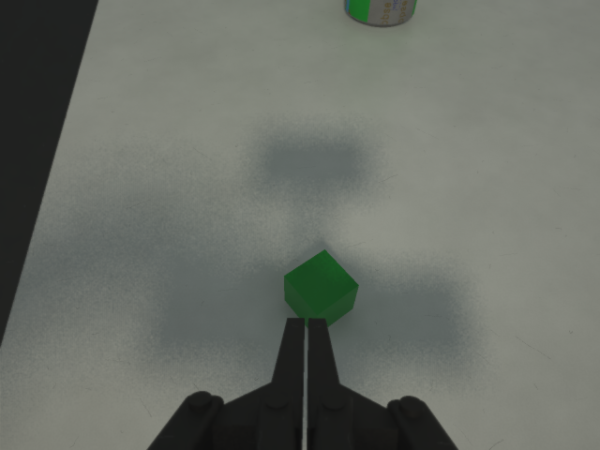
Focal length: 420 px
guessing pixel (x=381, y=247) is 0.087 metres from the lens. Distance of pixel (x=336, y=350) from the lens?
About 0.201 metres.

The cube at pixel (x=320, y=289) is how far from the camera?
About 0.192 metres.

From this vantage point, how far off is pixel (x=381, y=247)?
About 0.237 metres.

